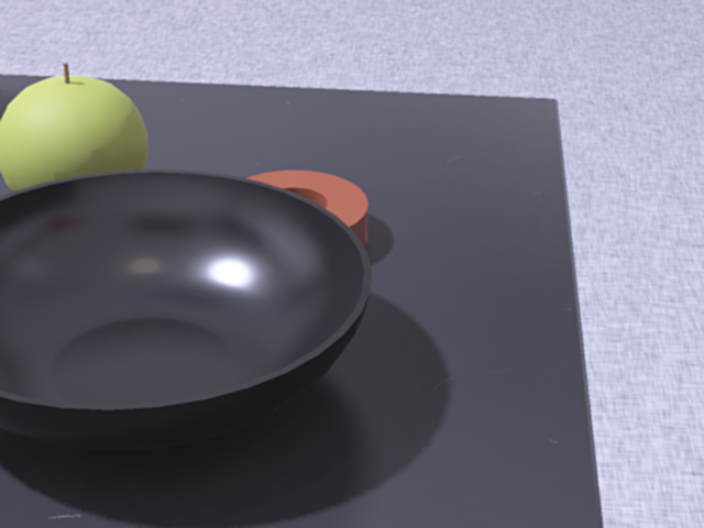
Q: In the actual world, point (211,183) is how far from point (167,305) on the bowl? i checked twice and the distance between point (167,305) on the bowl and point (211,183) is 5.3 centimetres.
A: The segment joining point (167,305) on the bowl and point (211,183) has a length of 5.3 centimetres.
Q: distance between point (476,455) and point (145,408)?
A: As the crow flies, point (476,455) to point (145,408) is 12 centimetres.
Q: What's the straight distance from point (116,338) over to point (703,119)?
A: A straight line from point (116,338) to point (703,119) would be 224.4 centimetres long.
